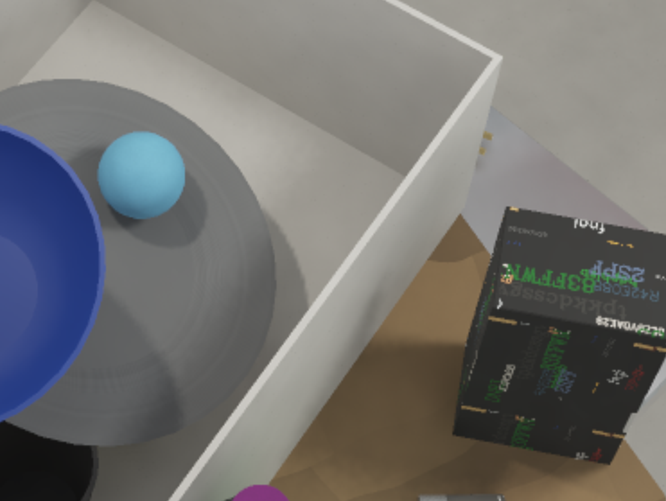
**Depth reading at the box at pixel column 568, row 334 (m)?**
~0.97 m.

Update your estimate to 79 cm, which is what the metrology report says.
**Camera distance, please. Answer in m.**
0.79 m.

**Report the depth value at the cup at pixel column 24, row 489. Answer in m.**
~0.866 m.

